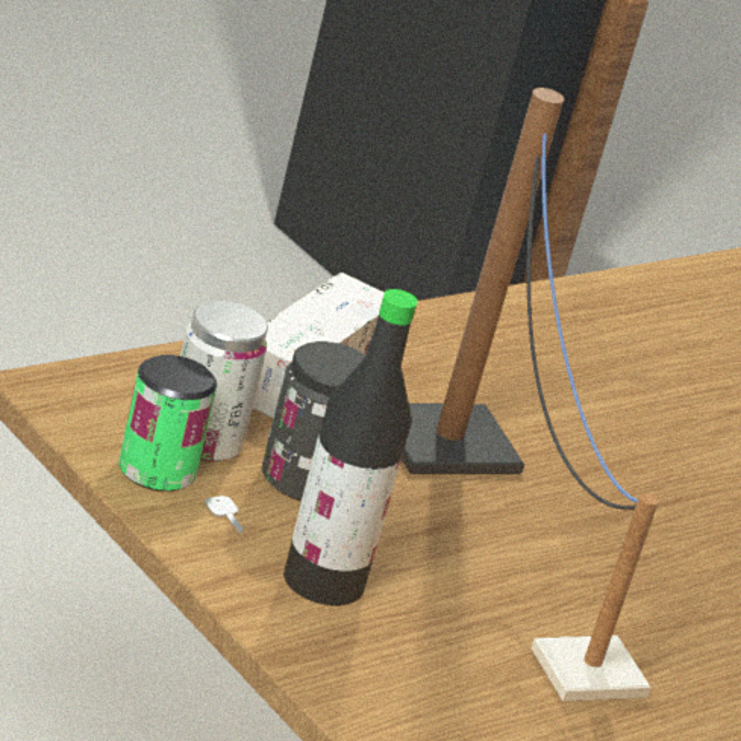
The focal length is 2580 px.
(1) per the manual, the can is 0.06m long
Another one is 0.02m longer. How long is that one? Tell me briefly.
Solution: That would be 0.08m.
